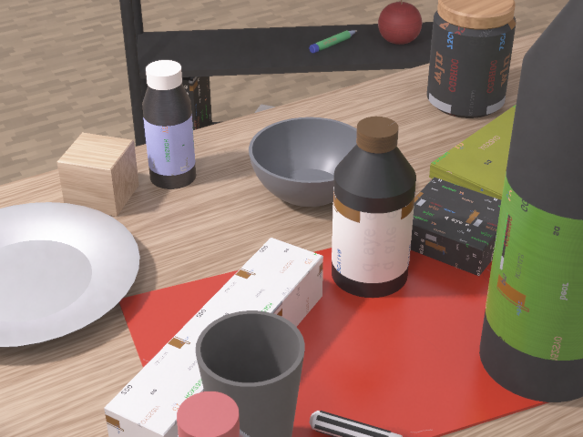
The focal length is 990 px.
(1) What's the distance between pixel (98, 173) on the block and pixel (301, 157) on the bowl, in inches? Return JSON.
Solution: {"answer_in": 7}
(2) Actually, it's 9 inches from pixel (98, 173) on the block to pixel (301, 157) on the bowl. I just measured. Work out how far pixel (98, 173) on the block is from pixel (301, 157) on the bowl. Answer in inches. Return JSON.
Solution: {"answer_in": 9}
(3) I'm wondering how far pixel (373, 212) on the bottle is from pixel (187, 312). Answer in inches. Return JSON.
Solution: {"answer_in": 8}
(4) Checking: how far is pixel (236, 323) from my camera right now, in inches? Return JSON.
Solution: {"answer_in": 29}
